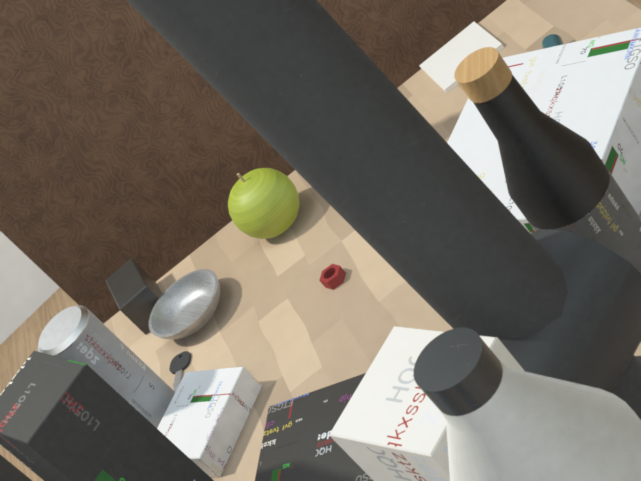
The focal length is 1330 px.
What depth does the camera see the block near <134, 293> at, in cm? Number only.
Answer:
125.3
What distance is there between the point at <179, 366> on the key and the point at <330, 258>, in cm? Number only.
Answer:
16.7
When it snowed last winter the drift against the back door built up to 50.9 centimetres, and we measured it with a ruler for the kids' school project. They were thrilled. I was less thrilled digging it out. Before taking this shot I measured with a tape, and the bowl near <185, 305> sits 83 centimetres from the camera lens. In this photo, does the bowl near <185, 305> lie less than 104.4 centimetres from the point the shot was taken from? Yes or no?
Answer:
Yes
